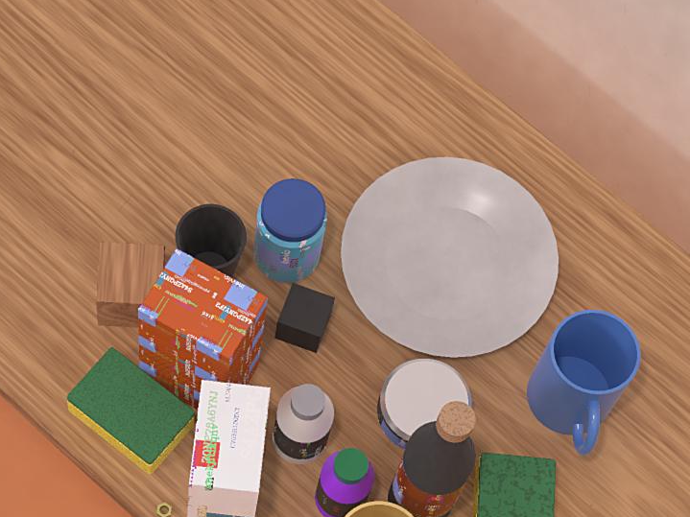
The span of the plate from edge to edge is 0.21m.
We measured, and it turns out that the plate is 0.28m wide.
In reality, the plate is 0.28m wide.
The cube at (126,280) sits 2.37m from the camera.
